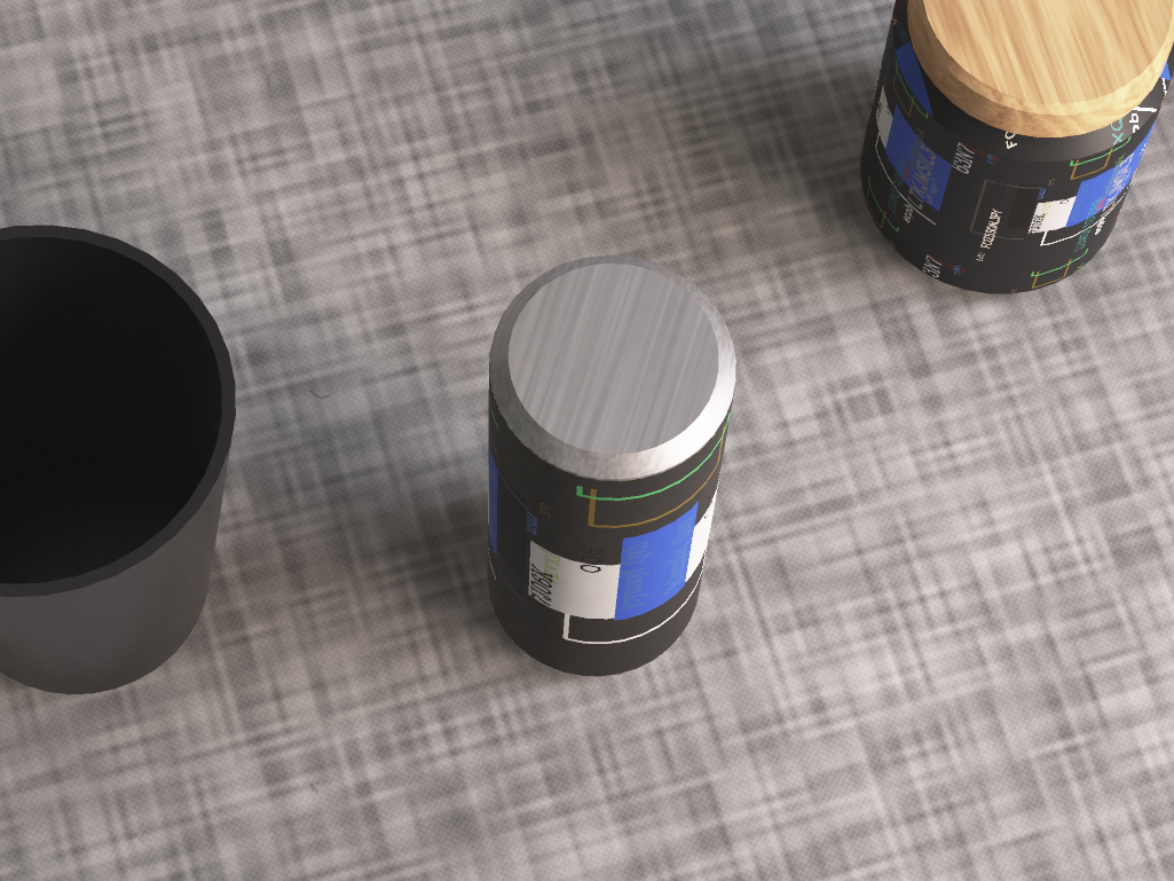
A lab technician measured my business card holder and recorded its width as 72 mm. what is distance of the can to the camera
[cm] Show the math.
Real size ~ 5.2 cm
Endpoints: (487, 464), (721, 468)
Size in the image = sqrt((721 - 487)**2 + (468 - 464)**2) = 234 px
Focal length ~ 3230 px
Distance = focal length * real size / size in the image = 3230 * 5.2 / 234 = 71.8 cm
